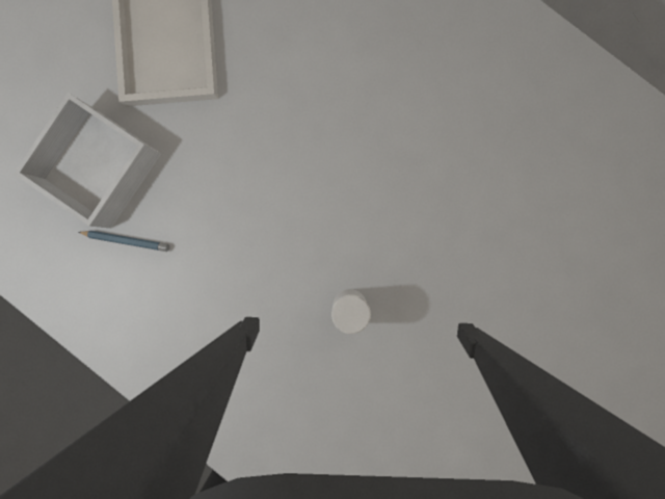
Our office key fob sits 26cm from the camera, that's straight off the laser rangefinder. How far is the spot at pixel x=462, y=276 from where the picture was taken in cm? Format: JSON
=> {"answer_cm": 40.7}
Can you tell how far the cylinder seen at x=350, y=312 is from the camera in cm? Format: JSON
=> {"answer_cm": 35.3}
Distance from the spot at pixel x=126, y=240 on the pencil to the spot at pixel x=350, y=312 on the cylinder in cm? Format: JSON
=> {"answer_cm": 24.4}
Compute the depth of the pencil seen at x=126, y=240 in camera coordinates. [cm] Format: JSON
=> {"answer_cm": 40.7}
